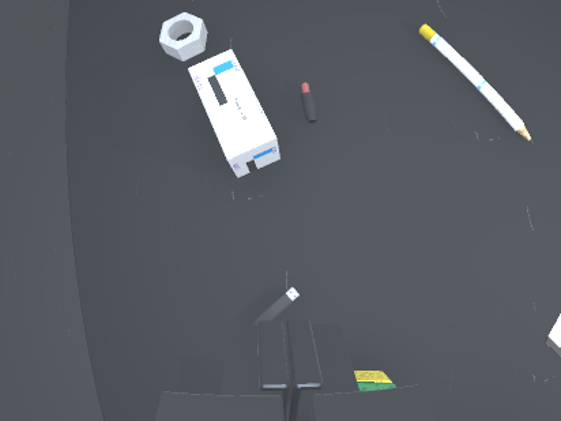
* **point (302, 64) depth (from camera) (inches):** 12.4
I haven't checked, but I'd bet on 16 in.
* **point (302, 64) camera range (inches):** 12.4
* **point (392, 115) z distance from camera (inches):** 11.8
